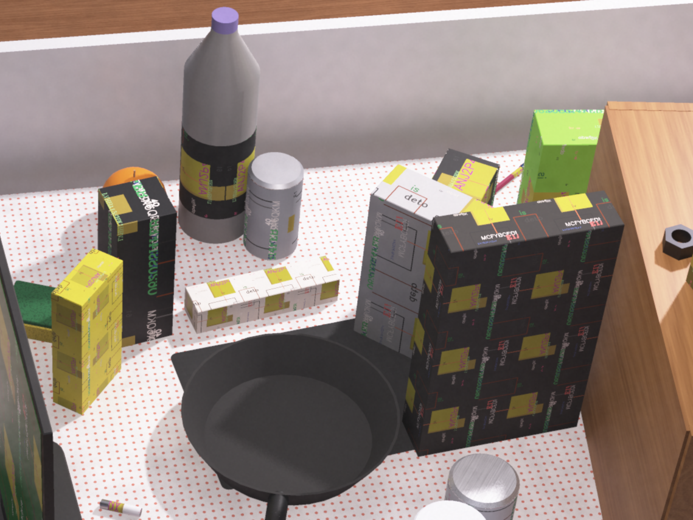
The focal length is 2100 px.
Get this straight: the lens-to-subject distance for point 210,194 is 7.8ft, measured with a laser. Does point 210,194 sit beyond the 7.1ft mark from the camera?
yes
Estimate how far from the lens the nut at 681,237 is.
6.7ft
